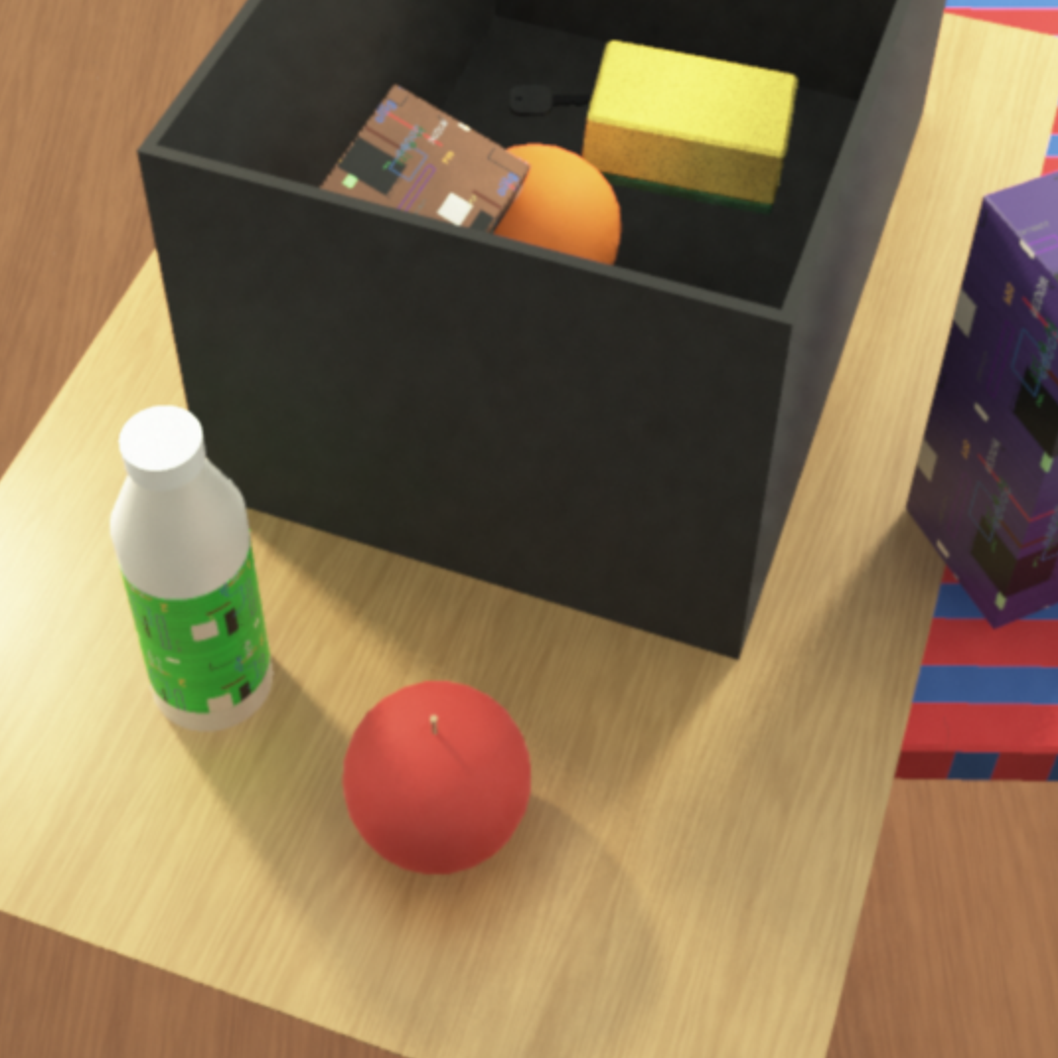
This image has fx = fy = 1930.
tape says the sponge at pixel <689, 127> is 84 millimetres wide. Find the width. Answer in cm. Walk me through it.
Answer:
True span ≈ 8.4 cm (as stated)
There's nothing to calculate: the width is 8.4 cm.
